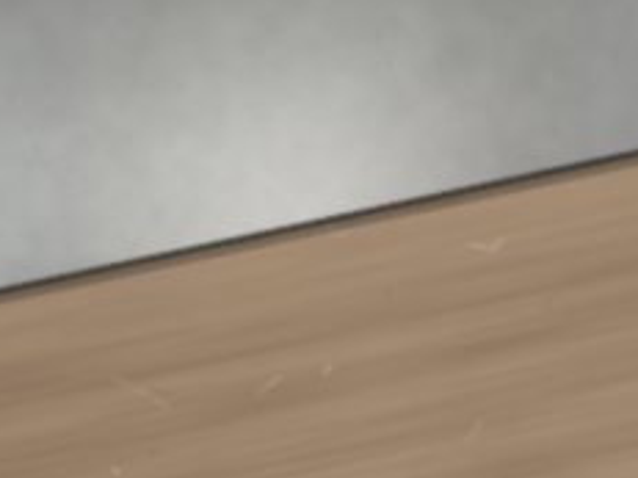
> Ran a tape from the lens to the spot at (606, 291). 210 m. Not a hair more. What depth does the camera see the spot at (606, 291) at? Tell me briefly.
210 m can't be right. It looks like about 210 millimetres.
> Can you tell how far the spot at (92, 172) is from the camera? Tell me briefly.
The spot at (92, 172) sits about 863 millimetres away.
